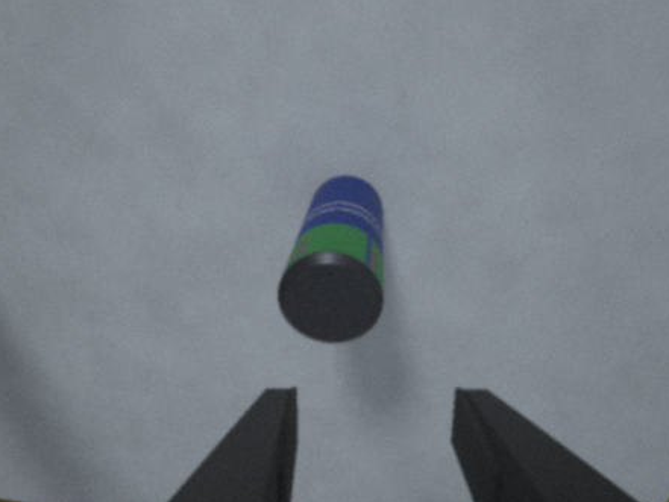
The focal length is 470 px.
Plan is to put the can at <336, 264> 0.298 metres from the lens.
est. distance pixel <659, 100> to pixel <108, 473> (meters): 0.6
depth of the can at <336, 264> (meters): 0.22
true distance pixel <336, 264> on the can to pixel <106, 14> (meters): 0.234
